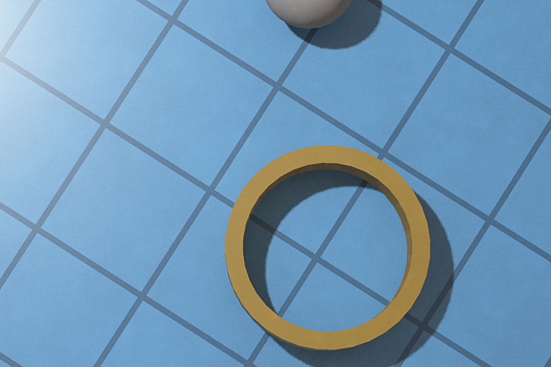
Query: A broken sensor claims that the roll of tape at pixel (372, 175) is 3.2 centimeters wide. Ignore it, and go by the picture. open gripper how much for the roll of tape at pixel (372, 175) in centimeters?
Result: Width-wise, the roll of tape at pixel (372, 175) comes in at 9.1 centimeters.
